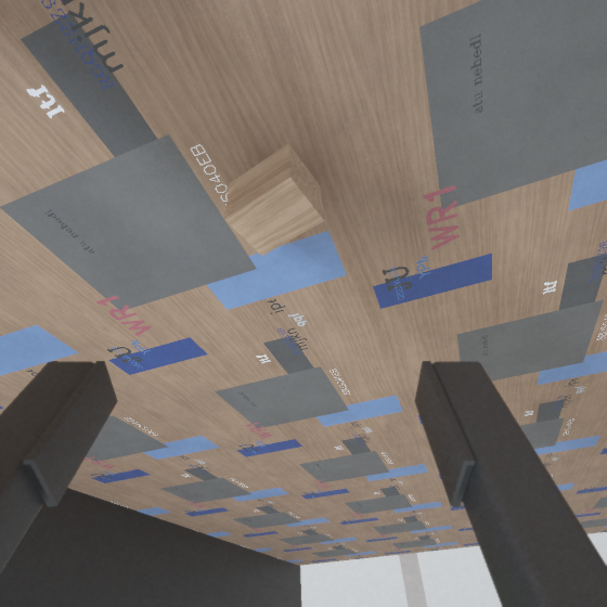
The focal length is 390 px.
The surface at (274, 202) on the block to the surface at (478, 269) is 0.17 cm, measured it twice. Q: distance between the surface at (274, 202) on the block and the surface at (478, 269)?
Roughly 0.17 metres. The 0.17 cm figure must have the wrong number or unit.
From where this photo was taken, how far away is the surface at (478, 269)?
The depth is 0.283 metres.
